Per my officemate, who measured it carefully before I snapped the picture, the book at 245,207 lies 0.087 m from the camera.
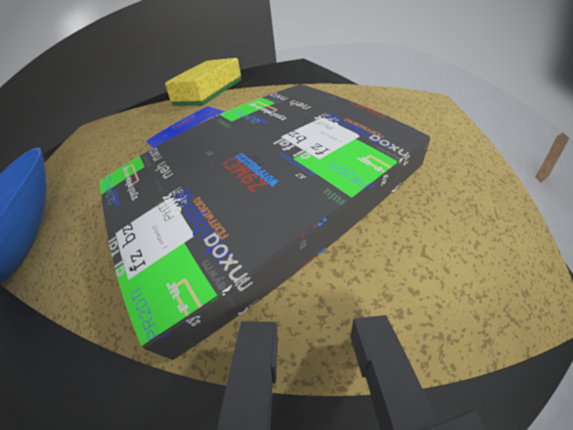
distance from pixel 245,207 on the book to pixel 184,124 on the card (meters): 0.136
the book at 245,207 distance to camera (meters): 0.087
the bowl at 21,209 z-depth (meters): 0.083
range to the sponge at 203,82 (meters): 0.194
